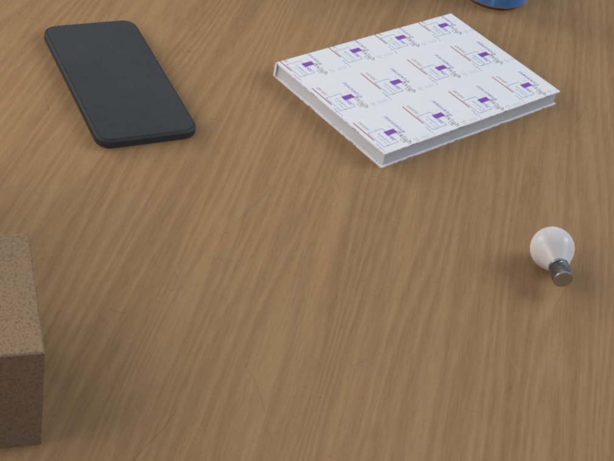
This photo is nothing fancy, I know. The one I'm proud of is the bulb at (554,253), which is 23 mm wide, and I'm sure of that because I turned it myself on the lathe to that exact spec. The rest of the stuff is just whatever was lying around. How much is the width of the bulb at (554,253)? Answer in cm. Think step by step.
True size = 2.3 cm (given)
No estimate is needed, so the answer is 2.3 cm.
